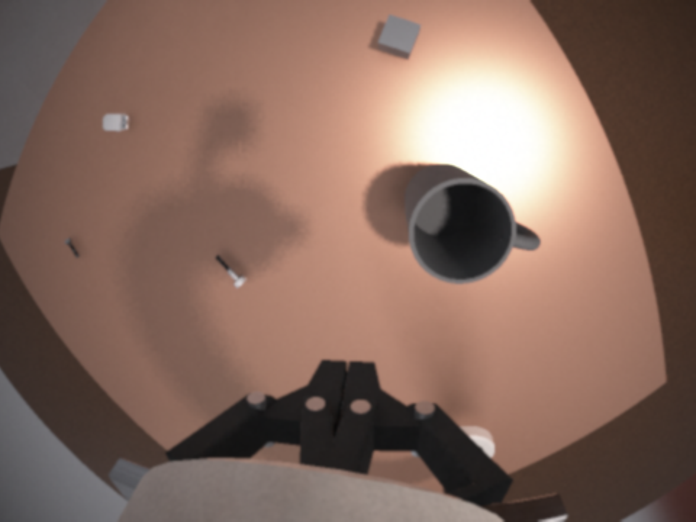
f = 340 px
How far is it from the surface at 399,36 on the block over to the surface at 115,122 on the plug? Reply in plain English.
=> Straight-line distance, the surface at 399,36 on the block to the surface at 115,122 on the plug: 297 mm.
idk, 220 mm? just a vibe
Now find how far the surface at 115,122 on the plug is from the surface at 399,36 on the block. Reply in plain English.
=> A string stretched from the surface at 399,36 on the block to the surface at 115,122 on the plug would measure 297 mm.
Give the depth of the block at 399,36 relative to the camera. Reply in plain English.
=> The range from the camera to the block at 399,36 is 215 mm.
